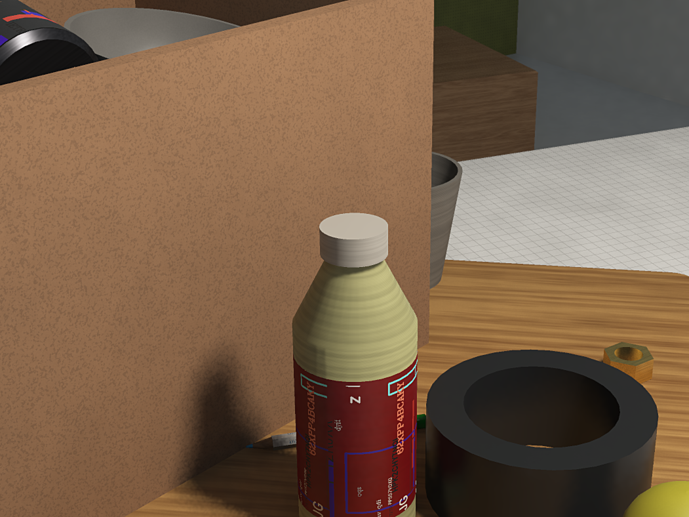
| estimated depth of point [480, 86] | 2843 mm |
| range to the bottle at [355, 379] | 529 mm |
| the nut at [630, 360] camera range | 717 mm |
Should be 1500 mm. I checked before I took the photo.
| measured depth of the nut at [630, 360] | 1500 mm |
